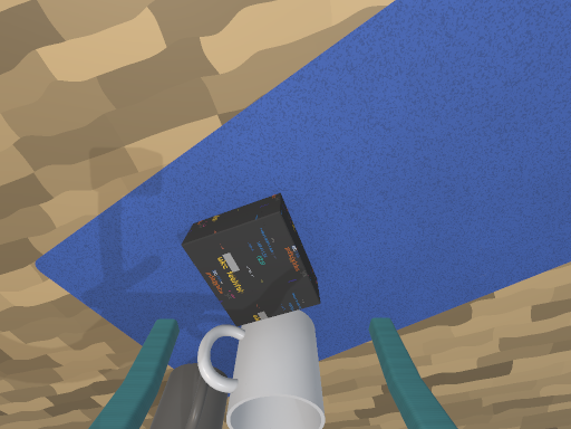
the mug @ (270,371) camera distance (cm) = 21
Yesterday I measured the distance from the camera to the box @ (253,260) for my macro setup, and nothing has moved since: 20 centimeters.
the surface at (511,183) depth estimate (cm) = 21
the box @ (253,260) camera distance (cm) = 20
